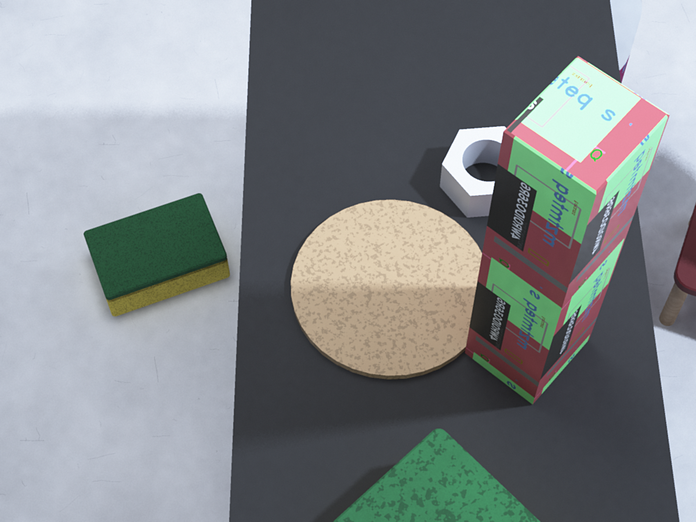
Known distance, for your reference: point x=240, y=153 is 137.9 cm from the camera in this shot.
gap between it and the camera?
137.9 cm.

